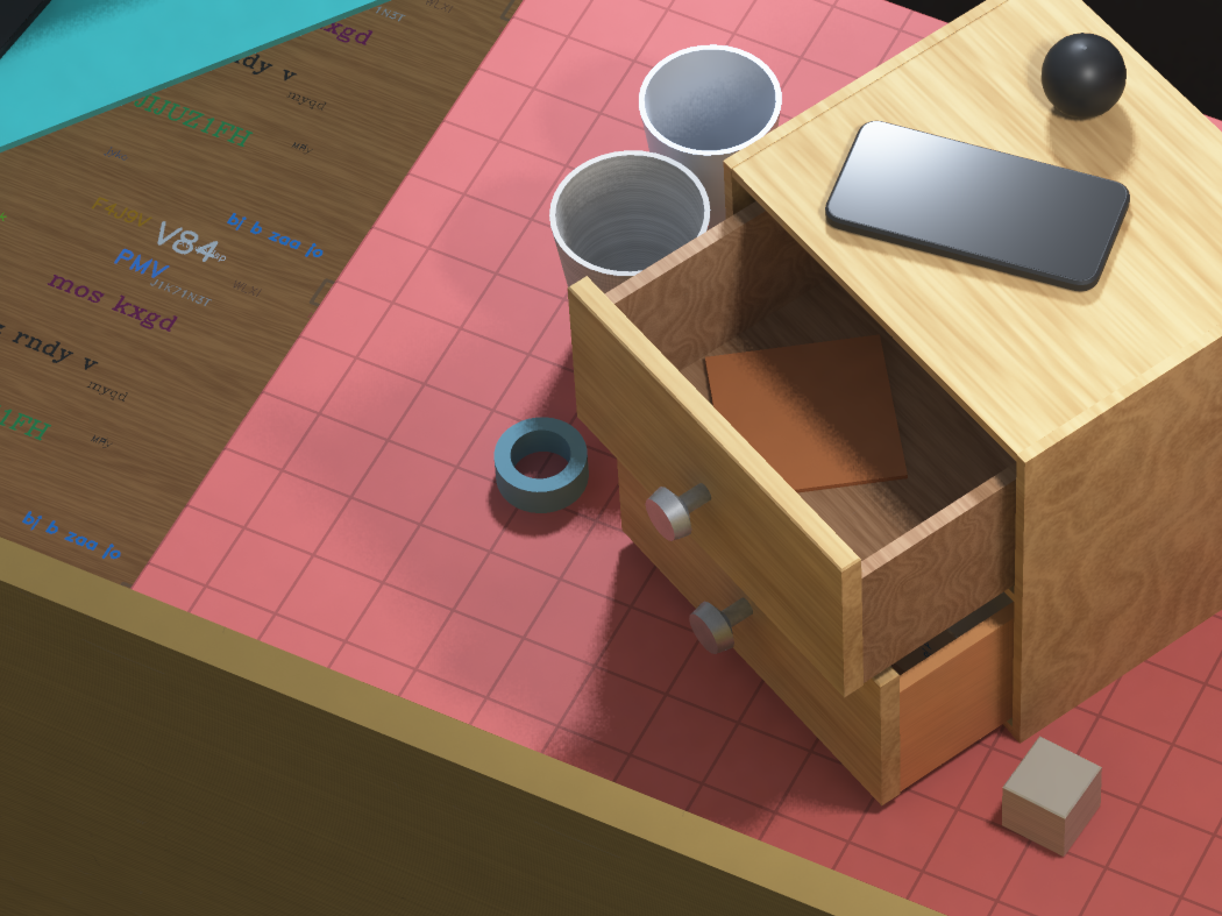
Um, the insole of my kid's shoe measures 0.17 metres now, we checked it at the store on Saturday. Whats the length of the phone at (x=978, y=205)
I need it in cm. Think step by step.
Depth: about 313.7 cm
Edge pixels: (842, 170), (1113, 240)
Size in pixels = sqrt((1113 - 842)^2 + (240 - 170)^2) = 280 px
Focal length: about 6340 px
Physical size = depth * size in pixels / focal length = 313.7 * 280 / 6340 = 13.9 cm
